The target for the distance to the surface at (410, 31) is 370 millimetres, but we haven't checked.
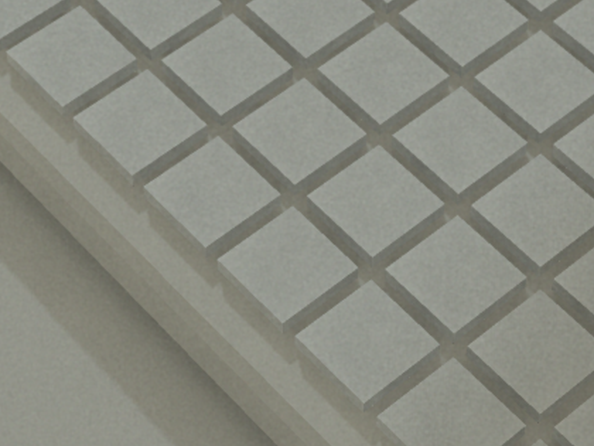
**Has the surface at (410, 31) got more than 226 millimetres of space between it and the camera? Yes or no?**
Yes.

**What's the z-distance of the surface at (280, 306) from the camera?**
~312 millimetres.

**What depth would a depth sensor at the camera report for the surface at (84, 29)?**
~344 millimetres.

